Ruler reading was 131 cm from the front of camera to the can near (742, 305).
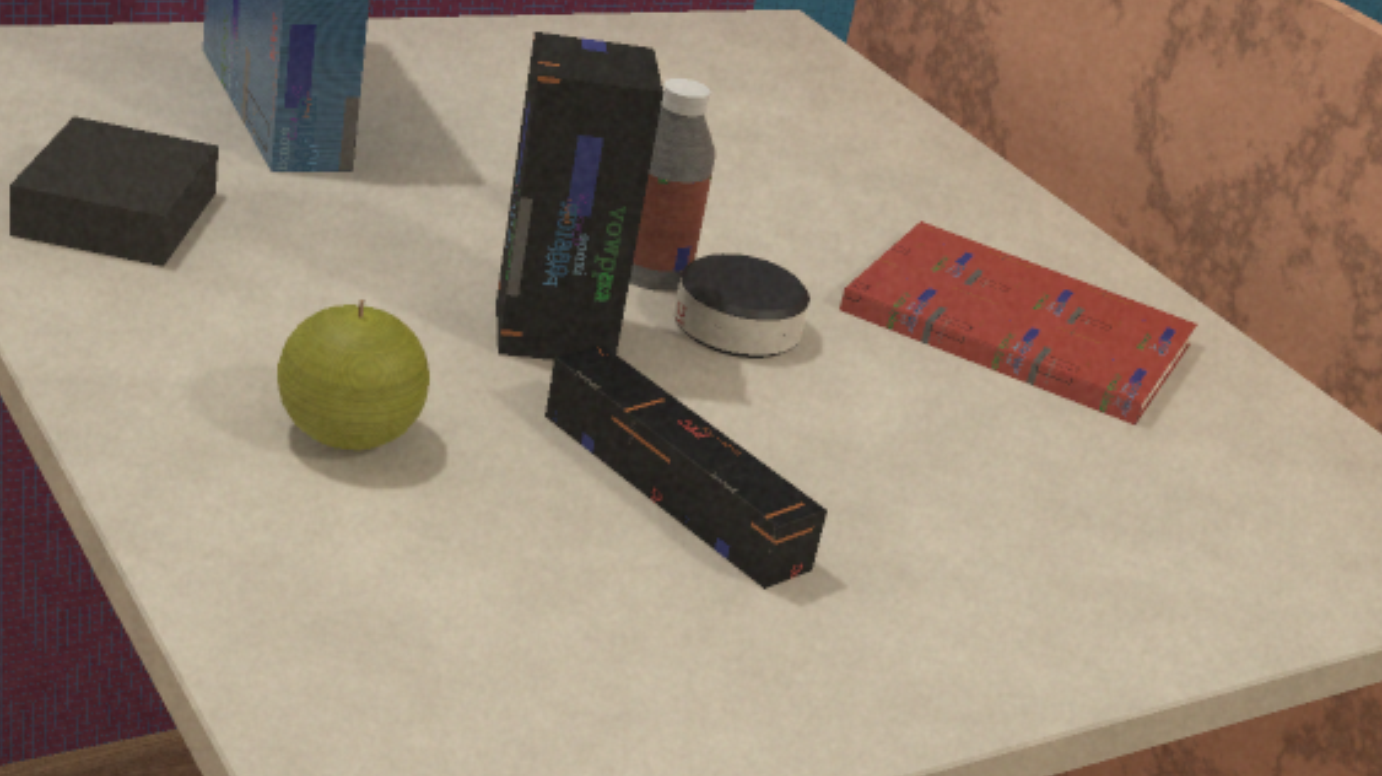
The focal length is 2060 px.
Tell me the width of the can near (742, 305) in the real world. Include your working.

Depth ≈ 131.0 cm (as stated)
Endpoints: (677, 293), (802, 318)
Span in the image = √((802 − 677)² + (318 − 293)²) = 127 px
Actual span = depth × span in the image ÷ focal length = 131.0 × 127 ÷ 2060 = 8.1 cm
